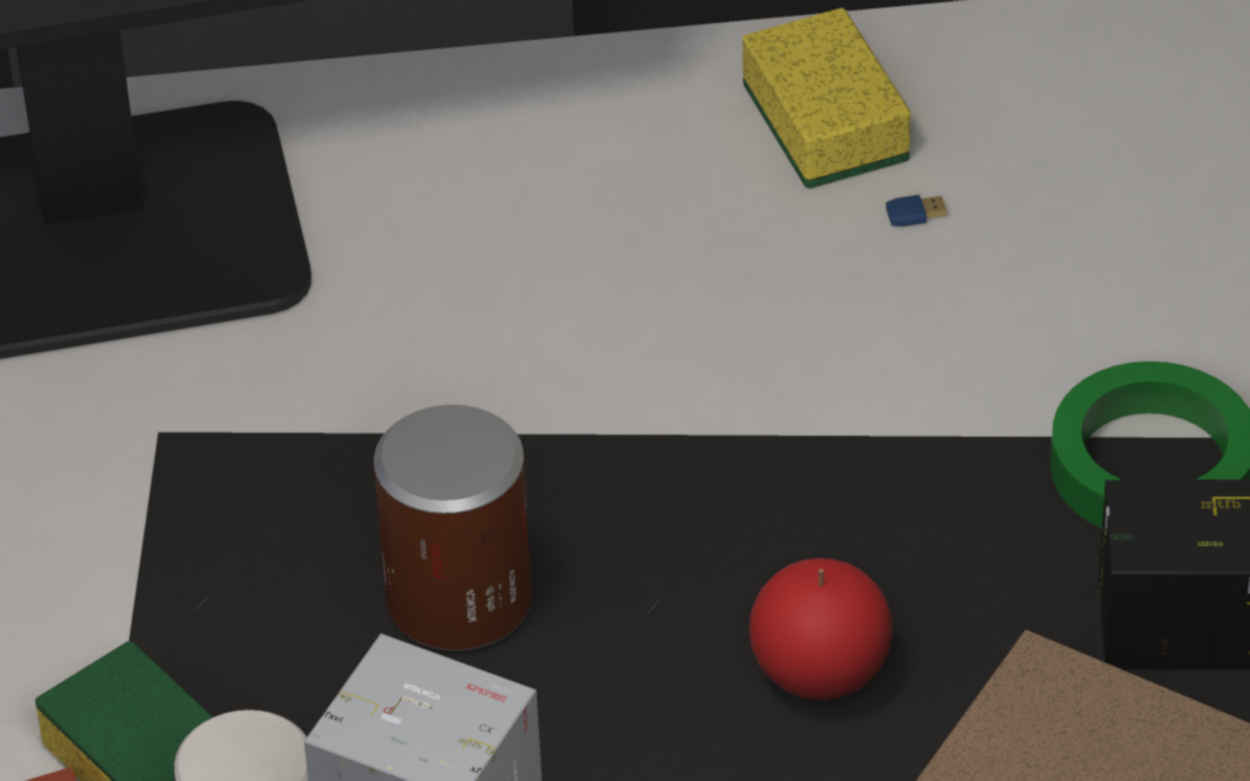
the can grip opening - 0.07 metres
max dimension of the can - 0.13 metres
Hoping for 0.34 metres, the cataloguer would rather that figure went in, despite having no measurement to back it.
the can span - 0.13 metres
